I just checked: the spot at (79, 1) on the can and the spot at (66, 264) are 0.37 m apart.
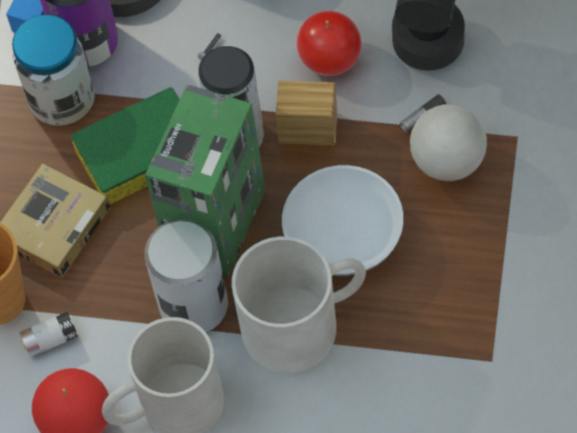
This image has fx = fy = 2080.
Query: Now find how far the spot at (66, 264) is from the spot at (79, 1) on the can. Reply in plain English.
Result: It's 0.37 m, as stated.
